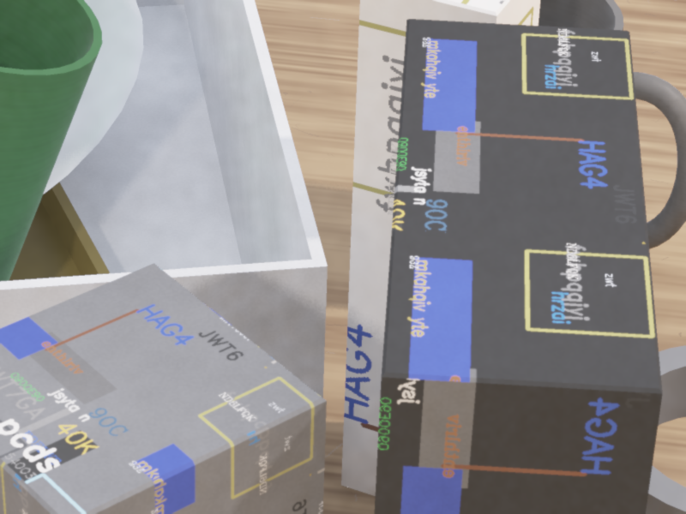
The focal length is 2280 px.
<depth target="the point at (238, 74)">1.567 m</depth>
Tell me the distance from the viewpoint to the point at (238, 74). 1.567 m
